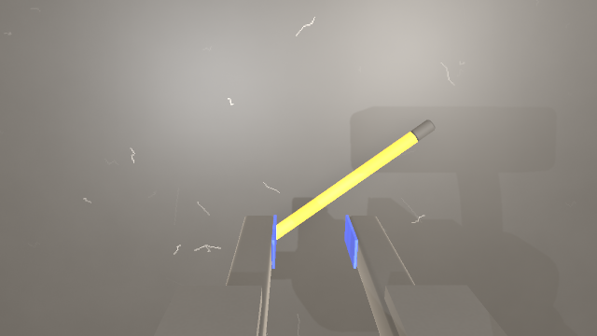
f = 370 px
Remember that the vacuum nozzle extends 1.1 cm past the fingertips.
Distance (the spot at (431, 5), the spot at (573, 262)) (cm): 20
